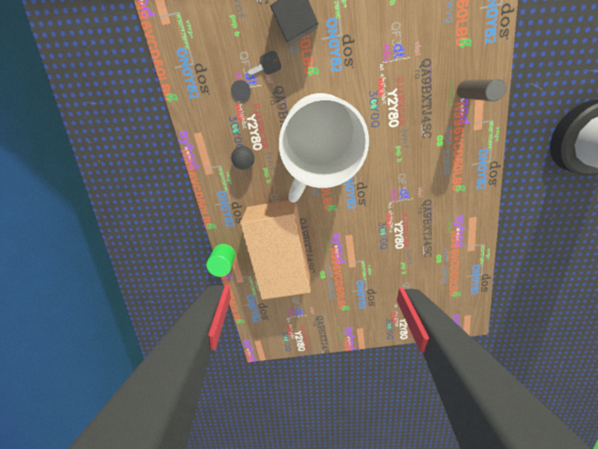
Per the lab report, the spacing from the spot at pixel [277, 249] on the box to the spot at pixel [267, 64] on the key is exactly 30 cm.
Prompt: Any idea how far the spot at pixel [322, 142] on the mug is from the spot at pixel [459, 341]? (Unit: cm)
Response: roughly 46 cm

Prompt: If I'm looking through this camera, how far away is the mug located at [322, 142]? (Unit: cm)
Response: roughly 55 cm

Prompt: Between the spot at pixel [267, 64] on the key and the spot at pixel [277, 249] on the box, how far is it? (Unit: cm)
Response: 30 cm

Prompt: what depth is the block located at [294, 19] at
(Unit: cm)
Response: roughly 44 cm

